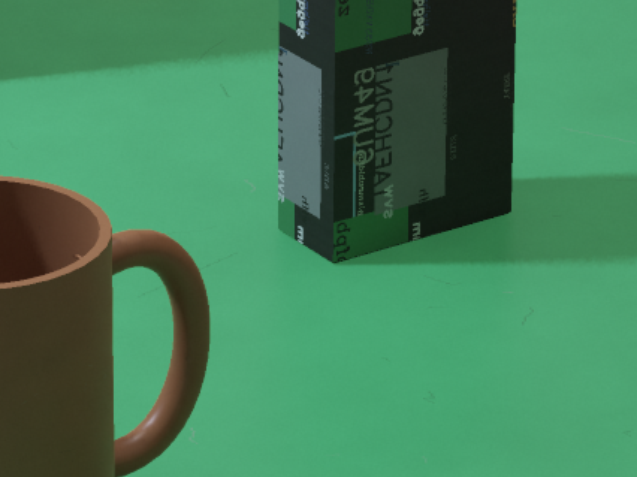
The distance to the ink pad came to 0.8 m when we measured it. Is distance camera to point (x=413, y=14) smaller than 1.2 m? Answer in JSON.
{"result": false}

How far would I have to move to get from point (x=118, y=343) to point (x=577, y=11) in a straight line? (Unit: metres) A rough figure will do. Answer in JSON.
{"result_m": 0.3}

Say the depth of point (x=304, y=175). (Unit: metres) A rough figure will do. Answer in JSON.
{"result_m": 1.5}

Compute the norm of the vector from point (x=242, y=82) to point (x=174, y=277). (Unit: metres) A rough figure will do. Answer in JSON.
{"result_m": 0.3}

